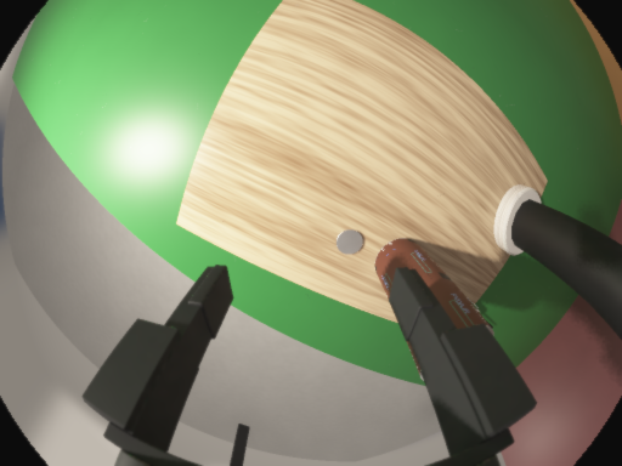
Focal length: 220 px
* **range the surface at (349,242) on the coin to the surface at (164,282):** 1310 millimeters
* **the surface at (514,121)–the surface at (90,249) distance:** 2105 millimeters
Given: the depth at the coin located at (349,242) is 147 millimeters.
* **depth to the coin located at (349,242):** 147 millimeters
